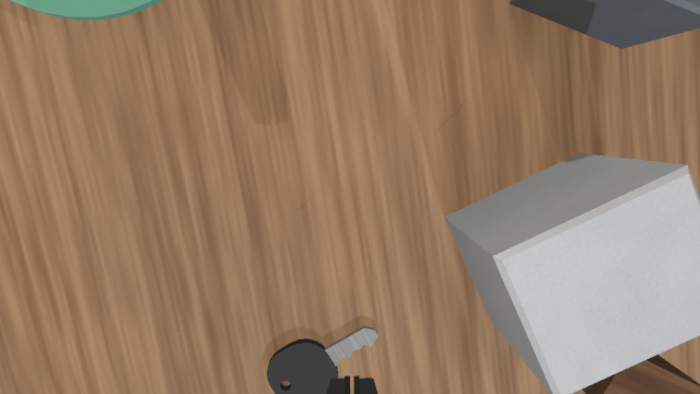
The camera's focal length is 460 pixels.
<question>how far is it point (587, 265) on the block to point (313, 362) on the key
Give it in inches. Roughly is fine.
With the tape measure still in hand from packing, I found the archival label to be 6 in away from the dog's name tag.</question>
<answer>about 4 in</answer>
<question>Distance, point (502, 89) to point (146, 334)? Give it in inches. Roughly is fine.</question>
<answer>about 6 in</answer>
